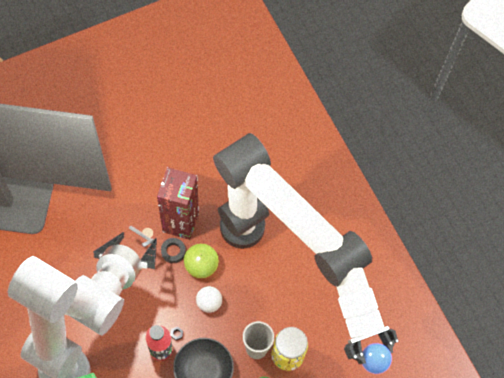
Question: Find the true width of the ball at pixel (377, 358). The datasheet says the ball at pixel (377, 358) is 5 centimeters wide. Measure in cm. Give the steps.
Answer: Physical span = 5.0 cm, as given
There's nothing to calculate: the width is 5.0 cm.
